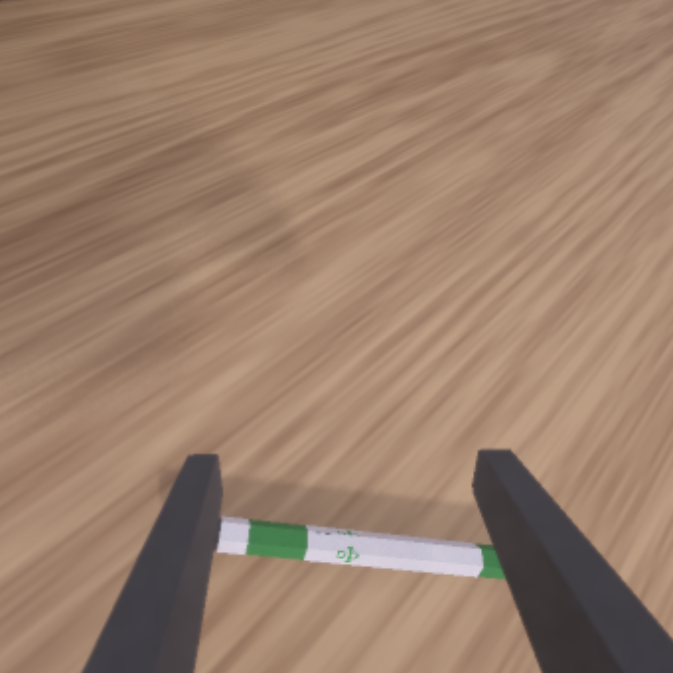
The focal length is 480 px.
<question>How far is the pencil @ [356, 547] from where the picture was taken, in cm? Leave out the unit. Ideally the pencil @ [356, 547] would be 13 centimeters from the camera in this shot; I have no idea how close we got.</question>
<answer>15</answer>
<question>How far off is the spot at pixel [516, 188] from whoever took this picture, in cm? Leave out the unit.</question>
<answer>29</answer>
